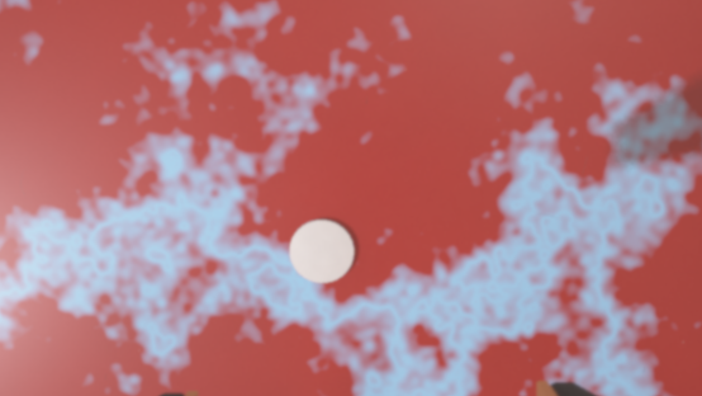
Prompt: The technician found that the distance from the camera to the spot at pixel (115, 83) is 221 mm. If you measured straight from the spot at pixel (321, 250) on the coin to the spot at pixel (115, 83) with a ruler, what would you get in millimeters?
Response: 100 mm.

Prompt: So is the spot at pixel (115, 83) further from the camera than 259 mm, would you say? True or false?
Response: False.

